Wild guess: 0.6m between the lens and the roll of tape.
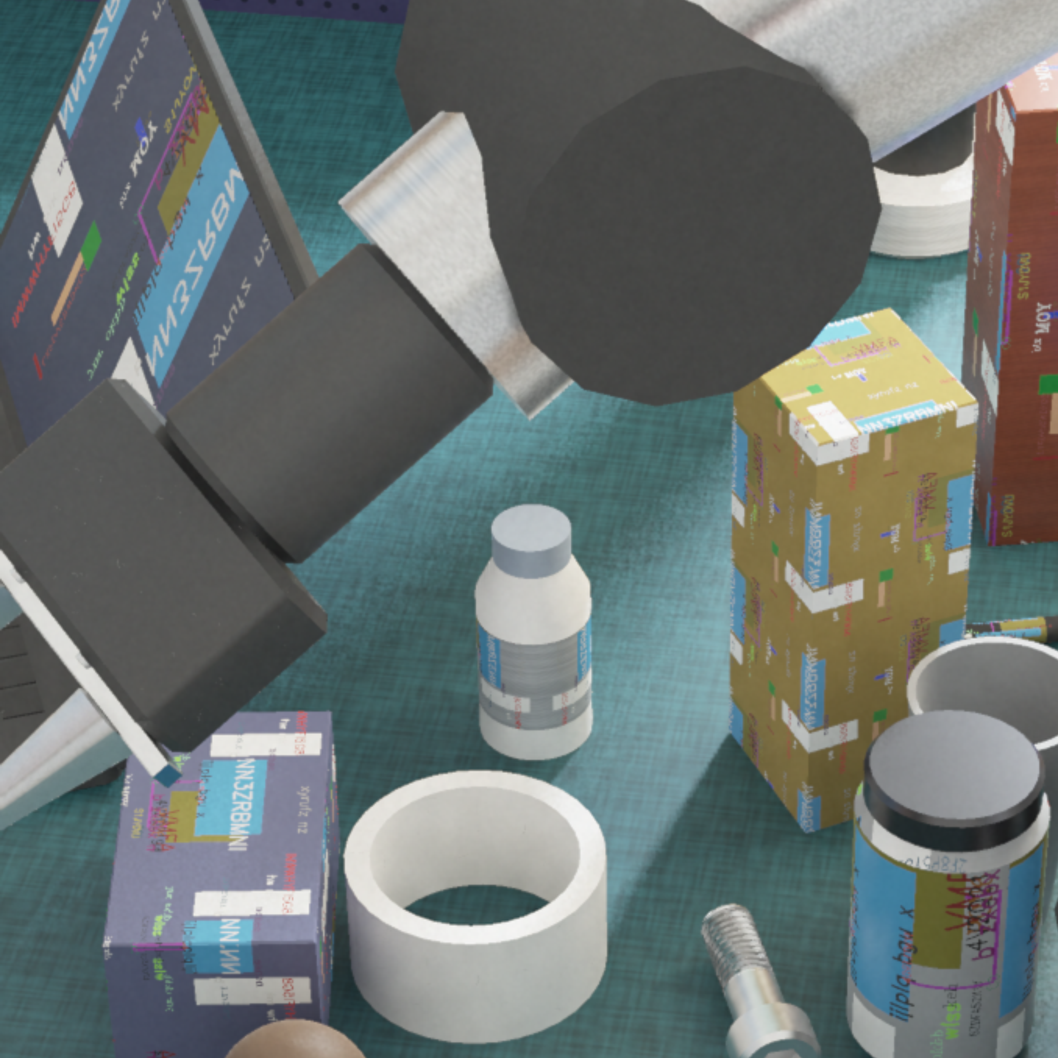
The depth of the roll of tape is 1.4m.
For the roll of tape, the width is 0.1m.
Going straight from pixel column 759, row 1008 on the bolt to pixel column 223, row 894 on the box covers 0.2m.
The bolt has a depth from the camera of 1.3m.
